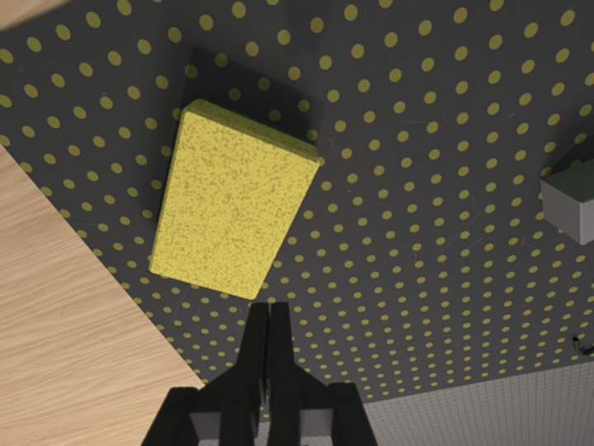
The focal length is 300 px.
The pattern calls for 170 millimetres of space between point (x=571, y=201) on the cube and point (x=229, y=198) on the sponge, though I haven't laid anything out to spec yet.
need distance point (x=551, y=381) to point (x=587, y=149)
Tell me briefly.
Roughly 1783 millimetres in a straight line.
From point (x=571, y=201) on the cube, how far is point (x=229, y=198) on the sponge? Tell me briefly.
Around 202 millimetres.
